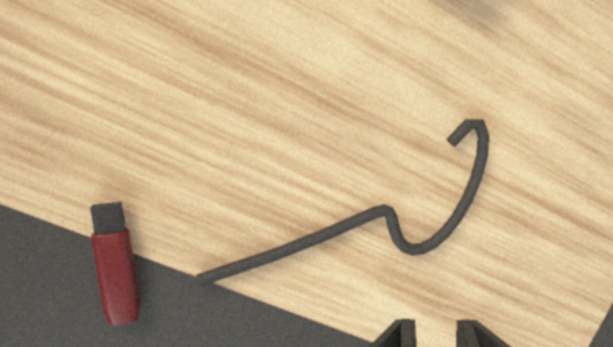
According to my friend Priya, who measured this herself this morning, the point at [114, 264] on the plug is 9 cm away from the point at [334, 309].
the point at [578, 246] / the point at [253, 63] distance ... 17 cm
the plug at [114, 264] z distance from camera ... 24 cm
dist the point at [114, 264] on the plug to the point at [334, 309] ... 9 cm
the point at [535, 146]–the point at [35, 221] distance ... 20 cm
